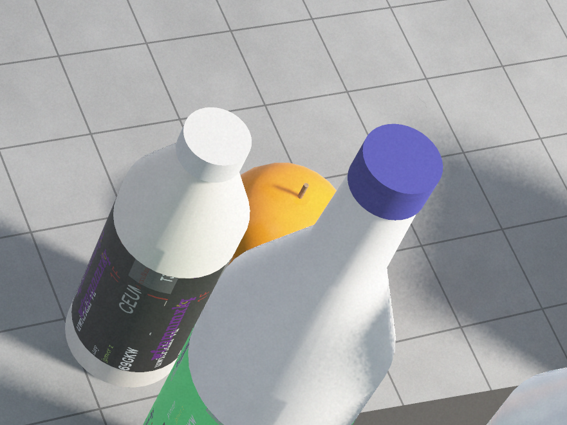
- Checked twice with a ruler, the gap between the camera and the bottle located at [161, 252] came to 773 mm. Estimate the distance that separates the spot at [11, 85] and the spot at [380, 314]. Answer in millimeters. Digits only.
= 290
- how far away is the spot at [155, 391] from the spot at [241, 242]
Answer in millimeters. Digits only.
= 68
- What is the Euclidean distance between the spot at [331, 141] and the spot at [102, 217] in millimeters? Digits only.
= 117
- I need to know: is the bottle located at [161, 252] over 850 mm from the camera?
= No.
